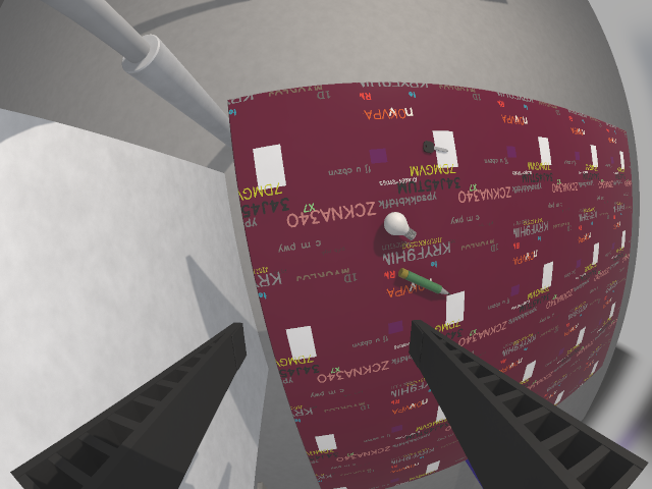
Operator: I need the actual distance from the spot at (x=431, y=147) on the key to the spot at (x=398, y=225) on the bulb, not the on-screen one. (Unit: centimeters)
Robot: 16 centimetres
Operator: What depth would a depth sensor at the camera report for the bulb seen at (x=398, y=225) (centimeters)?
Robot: 39.3 centimetres
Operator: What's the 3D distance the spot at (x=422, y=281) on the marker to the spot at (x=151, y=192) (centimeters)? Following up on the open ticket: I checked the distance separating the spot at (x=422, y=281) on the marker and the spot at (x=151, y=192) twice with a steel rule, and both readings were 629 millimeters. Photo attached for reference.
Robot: 62.9 centimetres
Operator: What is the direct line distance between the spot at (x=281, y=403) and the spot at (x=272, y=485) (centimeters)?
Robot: 124.3 centimetres
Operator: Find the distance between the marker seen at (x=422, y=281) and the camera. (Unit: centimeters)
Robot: 43.7 centimetres
